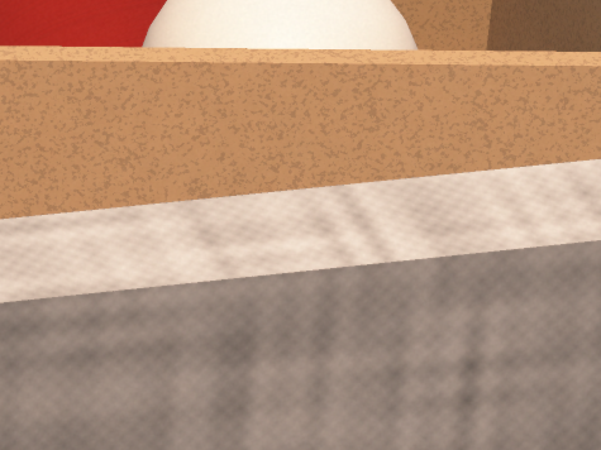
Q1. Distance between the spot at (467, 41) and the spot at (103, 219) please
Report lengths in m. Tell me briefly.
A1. Close to 0.966 m.

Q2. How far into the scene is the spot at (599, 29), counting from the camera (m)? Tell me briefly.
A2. I'd say 1.733 m.

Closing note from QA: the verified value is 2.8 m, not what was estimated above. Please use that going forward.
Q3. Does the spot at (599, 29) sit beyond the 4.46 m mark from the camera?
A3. no

